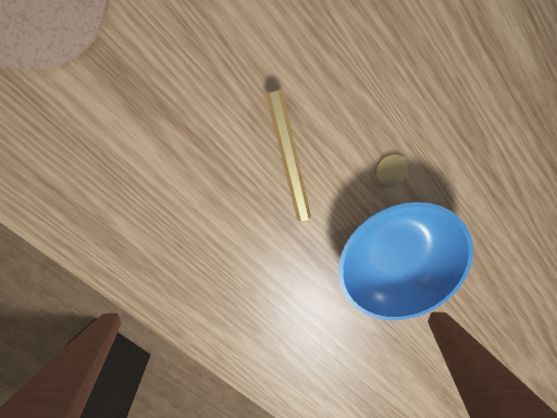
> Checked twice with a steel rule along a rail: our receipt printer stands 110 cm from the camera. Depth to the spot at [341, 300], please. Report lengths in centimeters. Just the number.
24.7
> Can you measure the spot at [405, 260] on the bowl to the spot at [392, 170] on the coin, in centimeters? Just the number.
6.7
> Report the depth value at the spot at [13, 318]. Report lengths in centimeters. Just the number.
132
